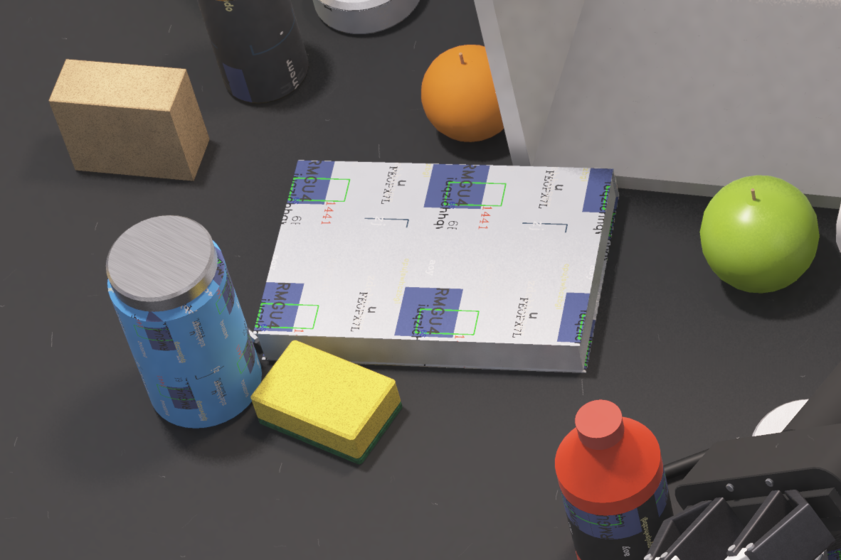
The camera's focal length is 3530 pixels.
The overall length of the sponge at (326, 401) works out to 0.3ft.
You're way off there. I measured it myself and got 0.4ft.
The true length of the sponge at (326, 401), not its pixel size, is 0.4ft.
